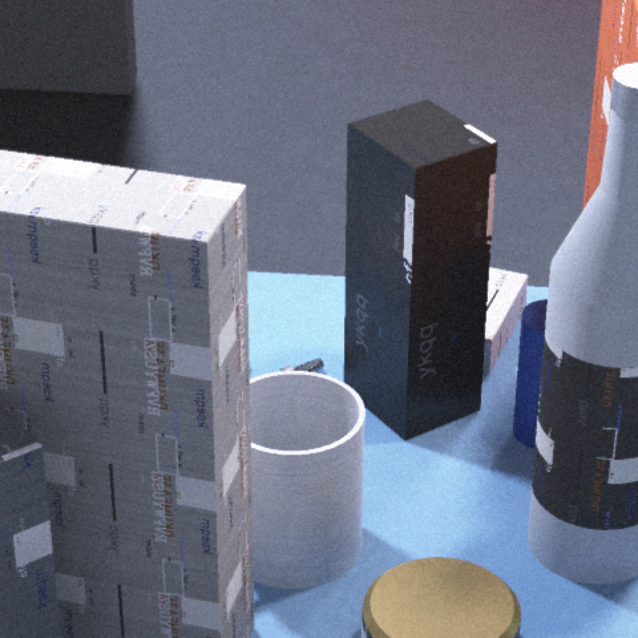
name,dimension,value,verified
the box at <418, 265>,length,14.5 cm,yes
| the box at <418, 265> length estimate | 14.5 cm |
